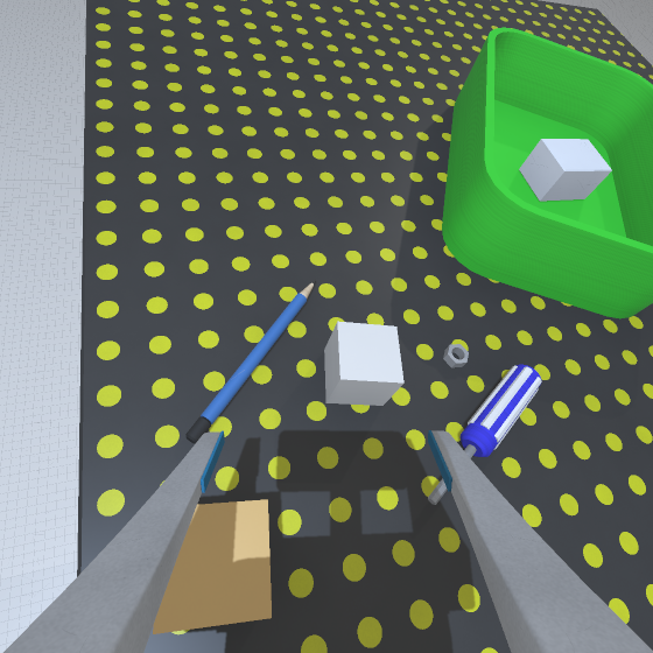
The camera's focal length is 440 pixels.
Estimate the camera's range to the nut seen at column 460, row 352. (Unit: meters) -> about 0.275 m
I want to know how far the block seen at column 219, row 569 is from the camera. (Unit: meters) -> about 0.158 m
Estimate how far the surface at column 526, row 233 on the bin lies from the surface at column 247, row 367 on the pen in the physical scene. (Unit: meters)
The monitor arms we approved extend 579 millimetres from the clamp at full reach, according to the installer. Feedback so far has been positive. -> about 0.192 m
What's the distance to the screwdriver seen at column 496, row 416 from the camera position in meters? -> about 0.239 m
